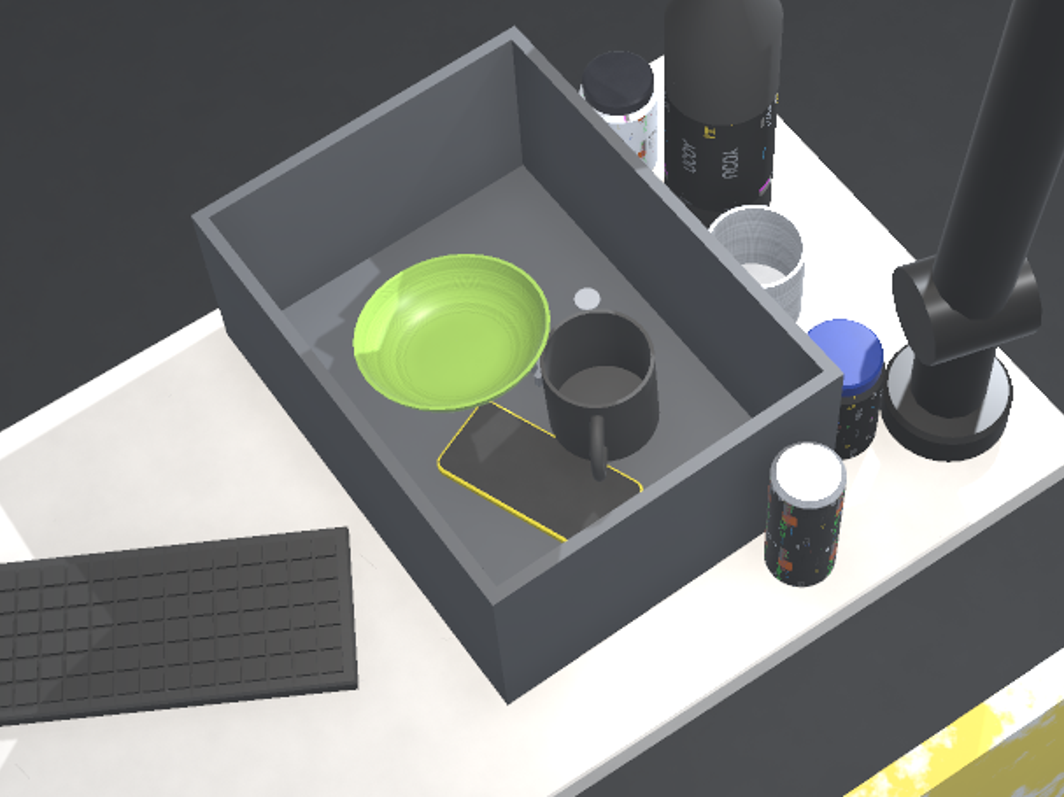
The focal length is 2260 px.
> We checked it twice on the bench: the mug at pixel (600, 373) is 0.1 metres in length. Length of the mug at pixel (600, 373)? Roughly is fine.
0.1 metres.
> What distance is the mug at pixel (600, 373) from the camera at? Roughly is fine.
About 1.5 metres.
